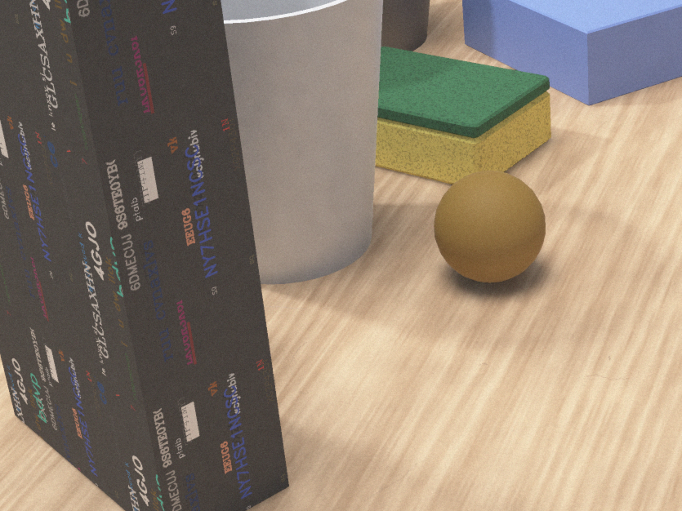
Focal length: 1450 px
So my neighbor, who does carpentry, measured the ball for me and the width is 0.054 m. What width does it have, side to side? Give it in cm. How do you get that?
Physical span = 5.4 cm, as given
No estimate is needed, so the answer is 5.4 cm.
